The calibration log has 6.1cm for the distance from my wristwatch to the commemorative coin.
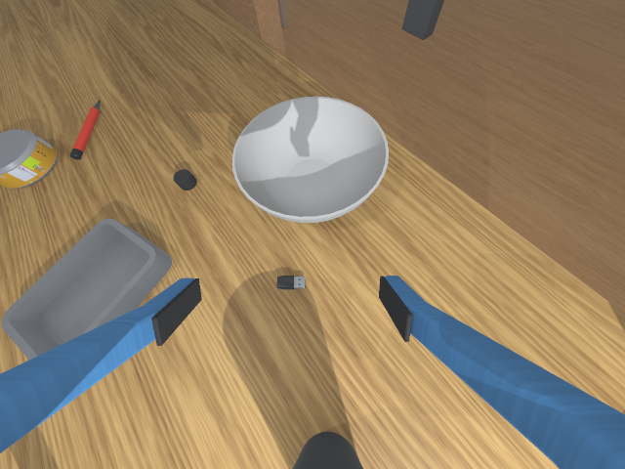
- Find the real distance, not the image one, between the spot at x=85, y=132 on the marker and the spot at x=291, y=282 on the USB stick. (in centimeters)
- 41.2cm
